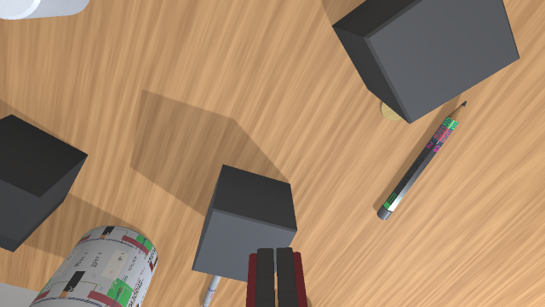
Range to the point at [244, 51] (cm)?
Roughly 18.2 cm.
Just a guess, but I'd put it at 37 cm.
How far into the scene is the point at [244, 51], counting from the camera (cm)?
Roughly 18.2 cm.
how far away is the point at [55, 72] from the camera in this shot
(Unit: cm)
Roughly 18.4 cm.
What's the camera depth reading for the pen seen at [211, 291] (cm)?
Roughly 27.4 cm.
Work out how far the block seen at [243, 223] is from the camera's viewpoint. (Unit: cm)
Roughly 17.6 cm.
